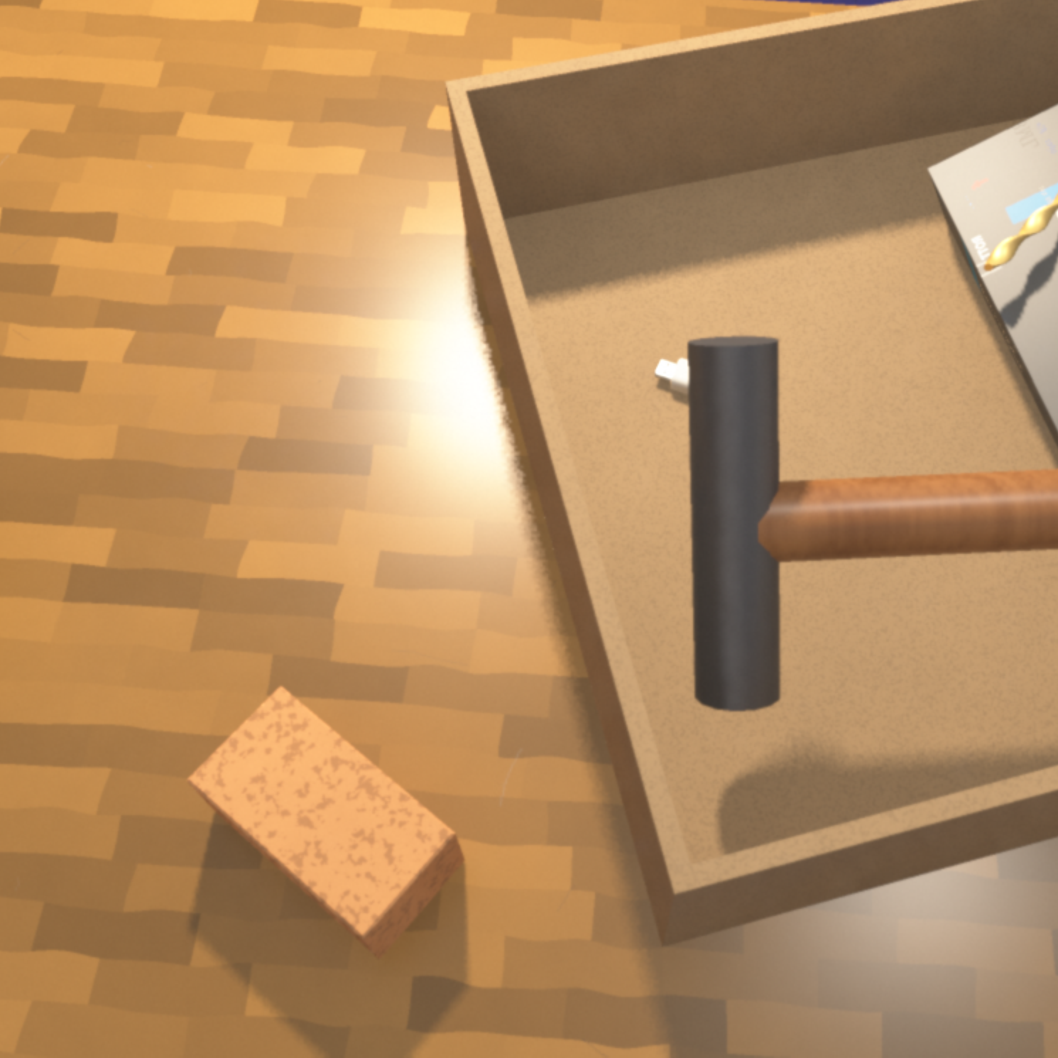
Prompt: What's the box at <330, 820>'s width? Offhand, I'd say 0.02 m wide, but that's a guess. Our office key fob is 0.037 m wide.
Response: Approx. 0.04 m

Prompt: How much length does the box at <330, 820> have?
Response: Approx. 0.078 m

